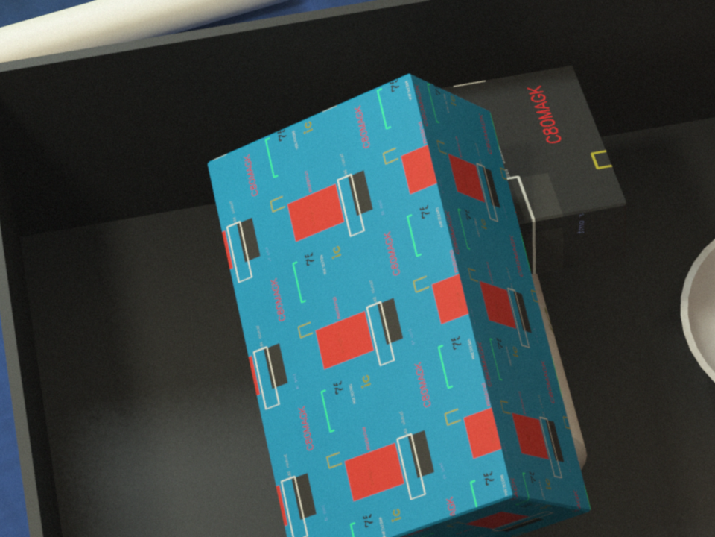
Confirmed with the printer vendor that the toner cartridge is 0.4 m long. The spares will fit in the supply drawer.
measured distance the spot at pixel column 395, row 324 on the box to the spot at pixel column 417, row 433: 0.04 m
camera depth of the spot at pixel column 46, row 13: 1.17 m
